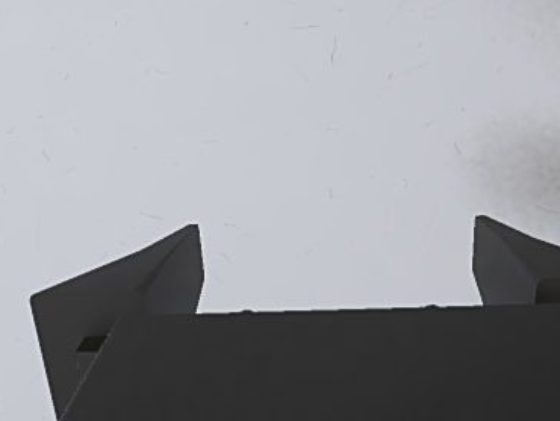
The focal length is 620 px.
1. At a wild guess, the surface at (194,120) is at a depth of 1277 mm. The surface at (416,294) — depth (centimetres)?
The depth is 41.1 cm.
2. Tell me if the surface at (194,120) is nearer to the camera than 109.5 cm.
yep
